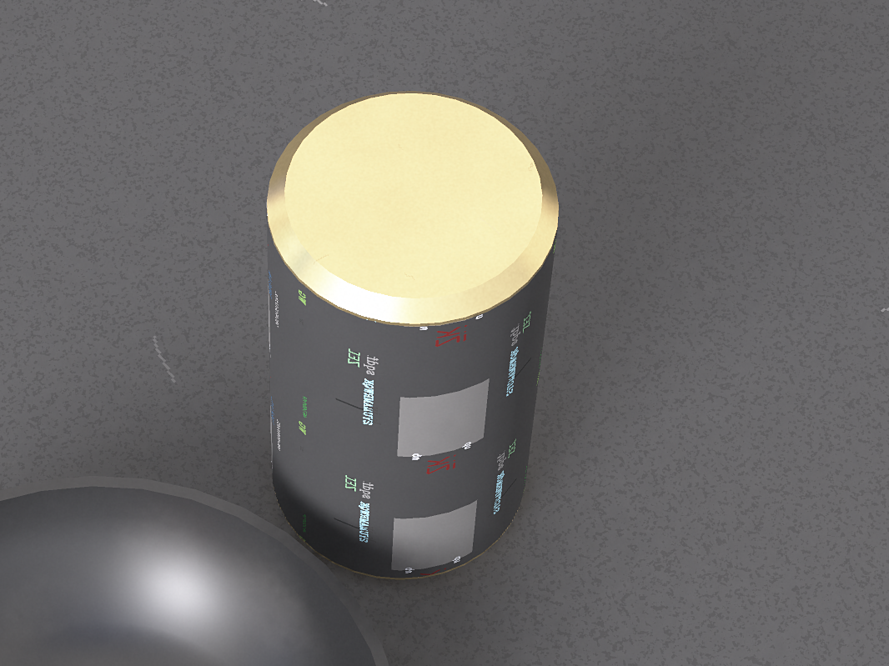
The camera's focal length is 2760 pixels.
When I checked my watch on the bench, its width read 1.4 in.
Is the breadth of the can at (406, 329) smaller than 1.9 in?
Nope

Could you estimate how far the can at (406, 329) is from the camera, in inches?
Roughly 23.9 in

